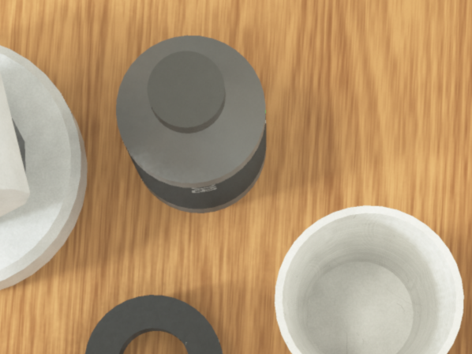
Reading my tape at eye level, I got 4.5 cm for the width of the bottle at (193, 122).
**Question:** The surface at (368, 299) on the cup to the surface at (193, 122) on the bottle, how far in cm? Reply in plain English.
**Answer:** 11.9 cm

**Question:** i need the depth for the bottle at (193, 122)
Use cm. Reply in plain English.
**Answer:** 52.9 cm.

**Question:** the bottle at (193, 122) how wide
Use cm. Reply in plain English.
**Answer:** 4.5 cm wide.

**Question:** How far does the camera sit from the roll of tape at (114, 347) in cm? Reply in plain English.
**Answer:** 60.9 cm.

